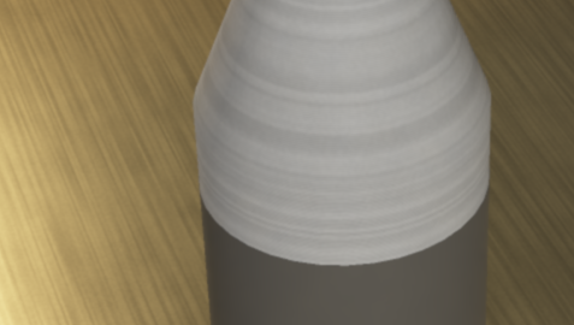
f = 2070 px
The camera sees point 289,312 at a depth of 0.36 m.
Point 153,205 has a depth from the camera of 0.52 m.
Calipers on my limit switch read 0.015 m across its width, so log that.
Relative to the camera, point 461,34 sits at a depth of 0.35 m.
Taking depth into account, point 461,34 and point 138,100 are 0.22 m apart.
